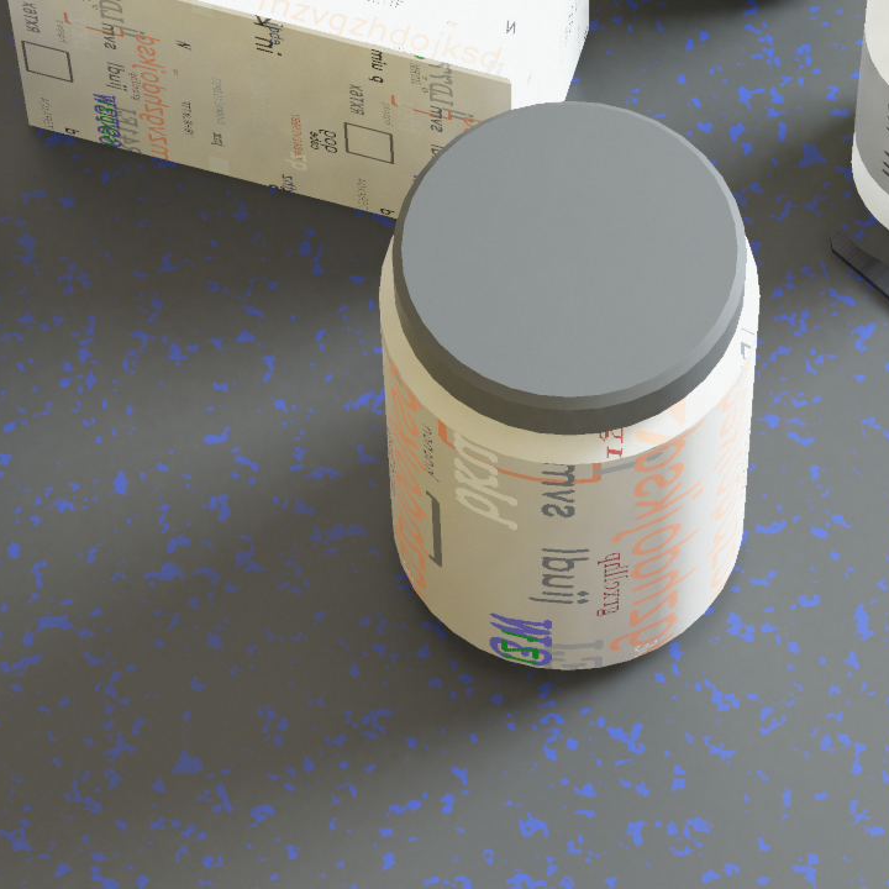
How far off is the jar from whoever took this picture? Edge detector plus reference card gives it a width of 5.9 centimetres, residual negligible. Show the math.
Actual size = 5.9 cm (from the question)
Edge pixels: (384, 385), (752, 385)
Apparent size = 752 - 384 = 368 px
Focal length ≈ 5270 px
Depth = focal length × actual size / apparent size = 5270 × 5.9 / 368 = 84.5 cm
